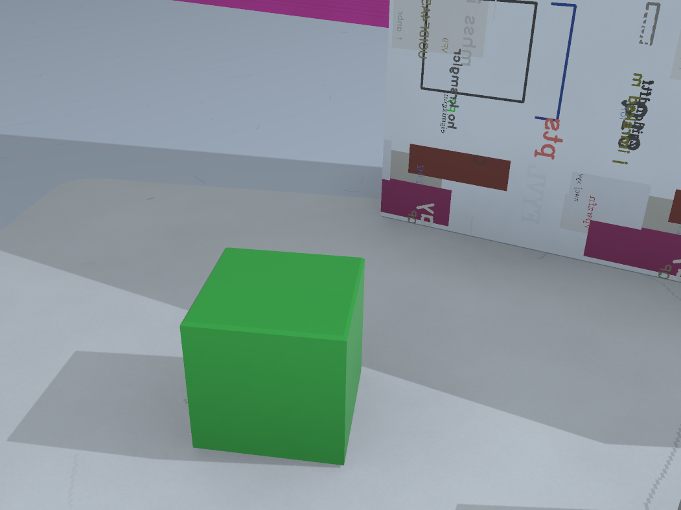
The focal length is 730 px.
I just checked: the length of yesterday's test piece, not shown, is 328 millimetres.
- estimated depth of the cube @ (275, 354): 154 millimetres
